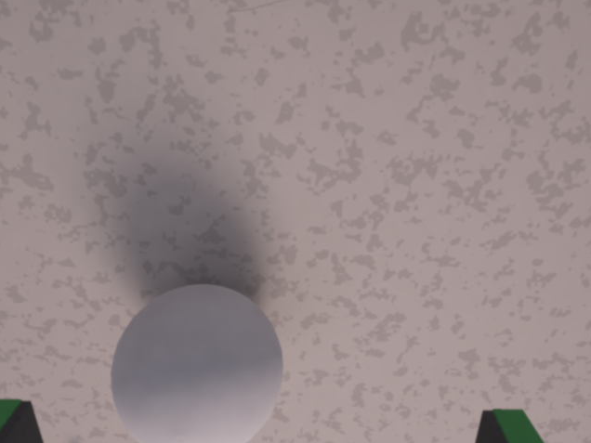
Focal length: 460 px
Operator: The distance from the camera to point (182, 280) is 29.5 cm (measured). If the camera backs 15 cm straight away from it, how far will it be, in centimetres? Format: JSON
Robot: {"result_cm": 44.5}
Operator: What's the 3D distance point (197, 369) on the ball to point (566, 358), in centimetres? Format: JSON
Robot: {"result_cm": 25.6}
